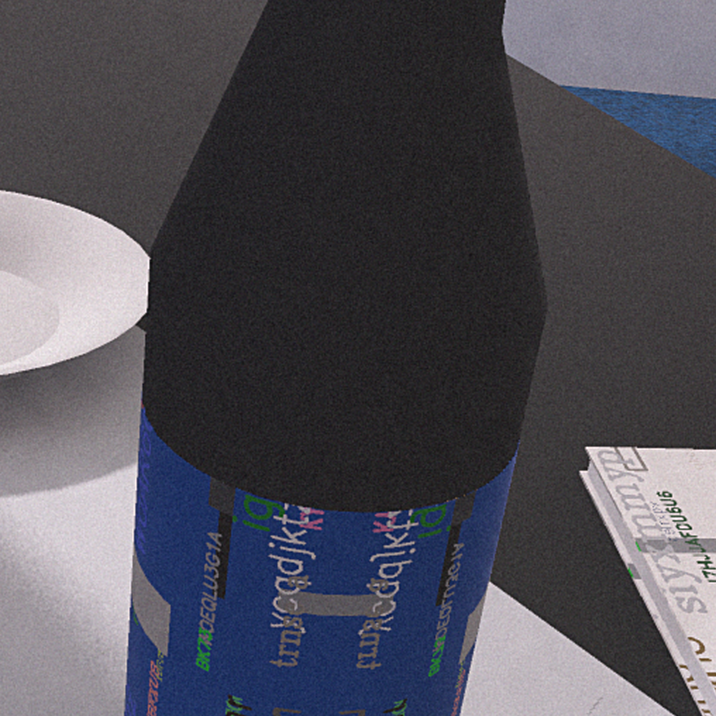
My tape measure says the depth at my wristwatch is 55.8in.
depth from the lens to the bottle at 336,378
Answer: about 7in
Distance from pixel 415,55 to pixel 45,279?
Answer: about 13in
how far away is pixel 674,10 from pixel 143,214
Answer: about 117.5in
